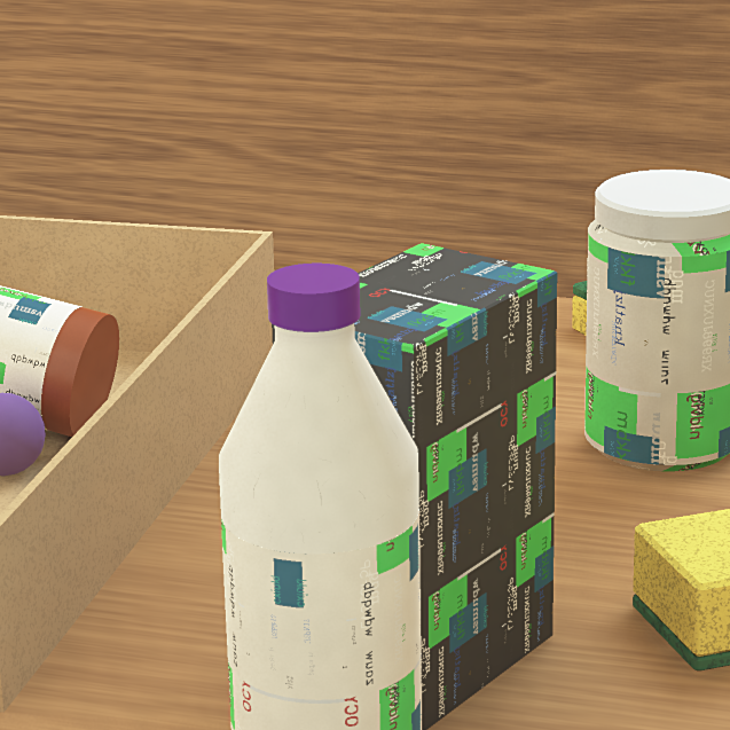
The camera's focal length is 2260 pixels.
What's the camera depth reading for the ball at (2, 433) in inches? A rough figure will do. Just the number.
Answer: 42
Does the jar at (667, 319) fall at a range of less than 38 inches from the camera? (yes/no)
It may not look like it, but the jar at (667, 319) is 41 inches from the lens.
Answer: no
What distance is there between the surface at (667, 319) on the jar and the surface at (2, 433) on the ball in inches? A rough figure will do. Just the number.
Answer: 12
